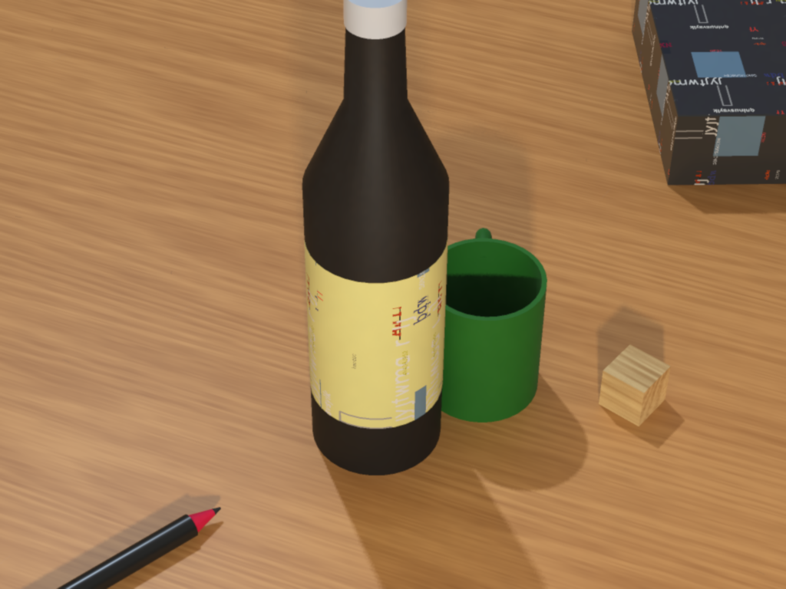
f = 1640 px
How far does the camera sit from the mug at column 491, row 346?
I'd estimate 93.3 cm.
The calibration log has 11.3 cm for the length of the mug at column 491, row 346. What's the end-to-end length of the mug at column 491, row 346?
The answer is 11.3 cm.
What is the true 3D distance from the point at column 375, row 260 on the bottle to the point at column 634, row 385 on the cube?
21.9 cm
